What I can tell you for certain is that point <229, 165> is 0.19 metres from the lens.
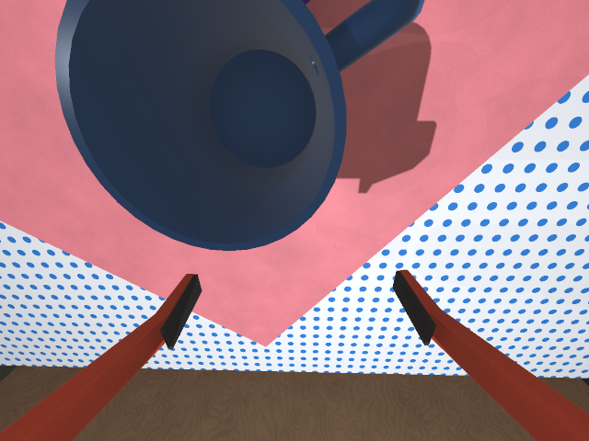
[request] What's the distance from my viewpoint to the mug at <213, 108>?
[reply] roughly 0.193 metres
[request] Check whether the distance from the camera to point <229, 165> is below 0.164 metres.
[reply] no
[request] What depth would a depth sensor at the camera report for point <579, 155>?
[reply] roughly 0.208 metres
